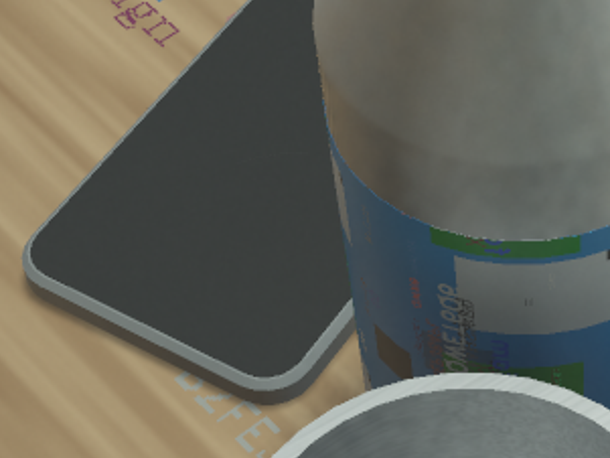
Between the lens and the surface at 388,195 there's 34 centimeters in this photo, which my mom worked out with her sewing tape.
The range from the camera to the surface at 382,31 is 32.5 centimeters.
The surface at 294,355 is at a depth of 44.1 centimeters.
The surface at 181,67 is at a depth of 50 centimeters.
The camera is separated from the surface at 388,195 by 34 centimeters.
